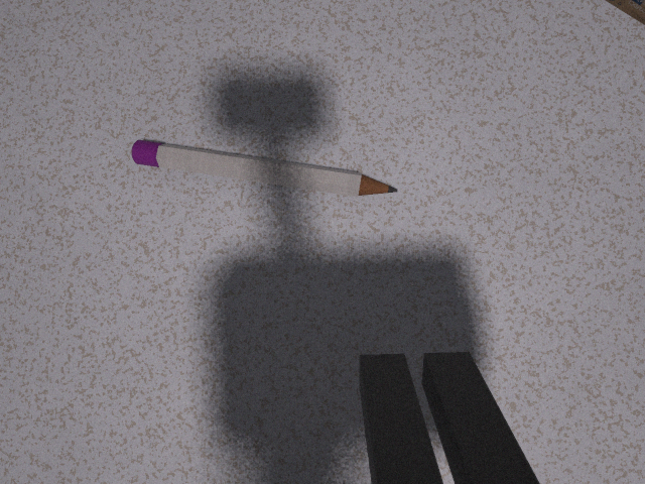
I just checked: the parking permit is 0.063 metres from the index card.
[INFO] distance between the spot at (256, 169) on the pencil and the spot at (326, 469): 0.12 metres
